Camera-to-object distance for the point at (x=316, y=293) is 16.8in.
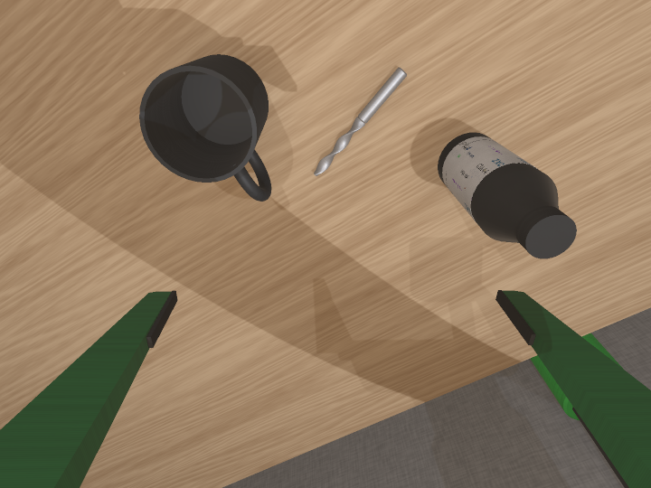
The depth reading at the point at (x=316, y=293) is 16.8in.
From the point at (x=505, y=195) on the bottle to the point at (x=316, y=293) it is 9in.
